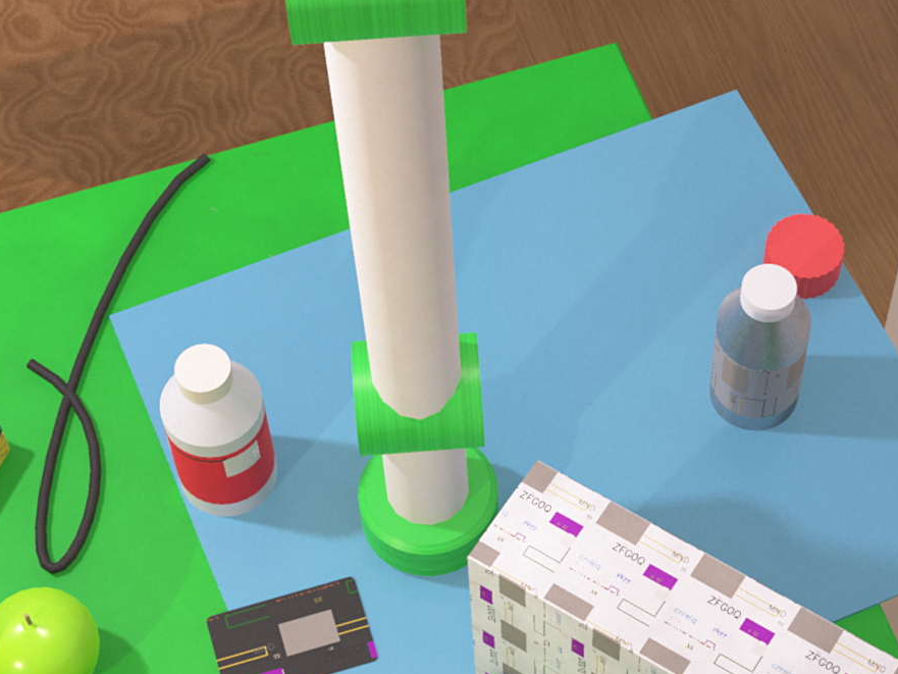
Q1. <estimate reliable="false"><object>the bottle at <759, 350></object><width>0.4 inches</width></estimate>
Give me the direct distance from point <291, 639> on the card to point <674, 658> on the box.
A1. 10.9 inches.

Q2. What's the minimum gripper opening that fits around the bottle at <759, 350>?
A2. 2 inches.

